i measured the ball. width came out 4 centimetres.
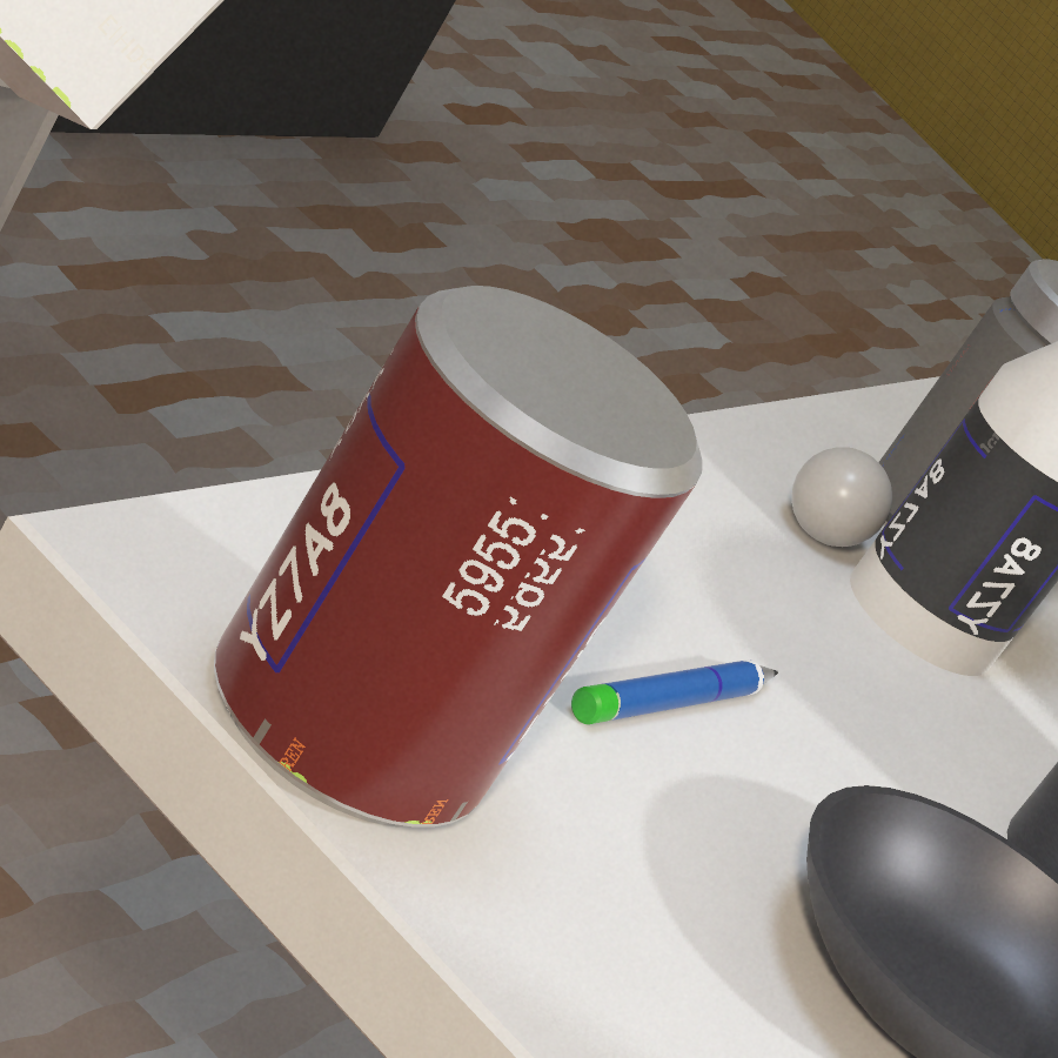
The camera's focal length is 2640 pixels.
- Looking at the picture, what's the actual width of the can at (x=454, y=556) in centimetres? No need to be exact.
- 9 centimetres
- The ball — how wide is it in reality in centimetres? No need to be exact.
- No need to estimate: it's 4 centimetres.
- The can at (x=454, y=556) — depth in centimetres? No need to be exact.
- 71 centimetres.
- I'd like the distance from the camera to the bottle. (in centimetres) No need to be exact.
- That's 101 centimetres.
